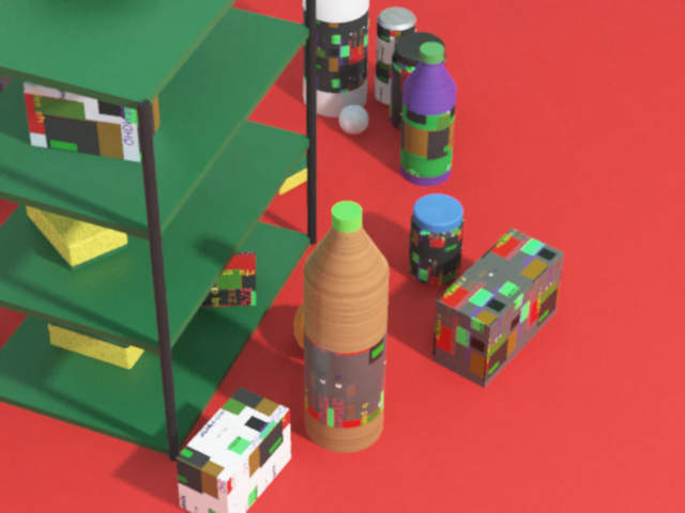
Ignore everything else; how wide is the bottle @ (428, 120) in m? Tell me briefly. About 0.07 m across.
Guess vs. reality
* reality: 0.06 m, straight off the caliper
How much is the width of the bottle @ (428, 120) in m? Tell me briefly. From what you told me, 0.06 m.
